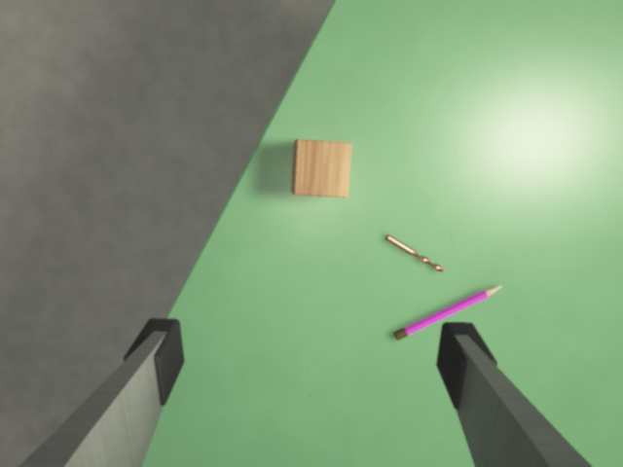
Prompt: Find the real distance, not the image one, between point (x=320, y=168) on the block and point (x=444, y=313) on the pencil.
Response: It comes to 0.188 metres.

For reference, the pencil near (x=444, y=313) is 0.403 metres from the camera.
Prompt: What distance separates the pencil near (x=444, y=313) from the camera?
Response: It's 0.403 metres.

